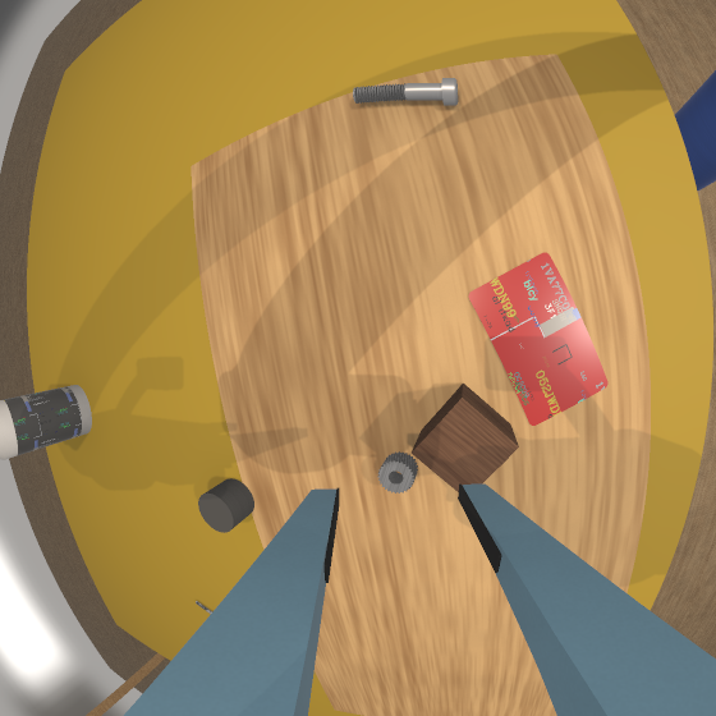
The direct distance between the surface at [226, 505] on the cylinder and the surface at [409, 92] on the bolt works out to 30 cm.
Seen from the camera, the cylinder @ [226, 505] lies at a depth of 22.4 cm.
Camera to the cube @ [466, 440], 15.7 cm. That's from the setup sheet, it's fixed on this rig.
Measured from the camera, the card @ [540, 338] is 17.4 cm away.
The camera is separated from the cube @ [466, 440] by 15.7 cm.
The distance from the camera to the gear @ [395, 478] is 20.1 cm.
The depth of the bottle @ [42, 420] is 25.4 cm.
